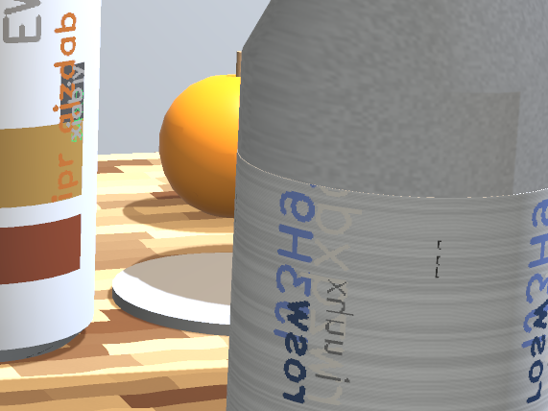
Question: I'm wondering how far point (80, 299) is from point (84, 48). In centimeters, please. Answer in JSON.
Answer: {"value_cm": 8.2}

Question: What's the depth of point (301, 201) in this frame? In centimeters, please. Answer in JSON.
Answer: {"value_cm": 39.4}

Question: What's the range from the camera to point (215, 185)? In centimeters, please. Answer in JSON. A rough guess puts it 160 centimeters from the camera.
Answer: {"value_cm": 82.6}

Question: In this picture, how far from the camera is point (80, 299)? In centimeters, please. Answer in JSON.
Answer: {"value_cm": 67.2}

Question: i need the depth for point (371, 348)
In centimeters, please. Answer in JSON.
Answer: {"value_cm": 39.4}

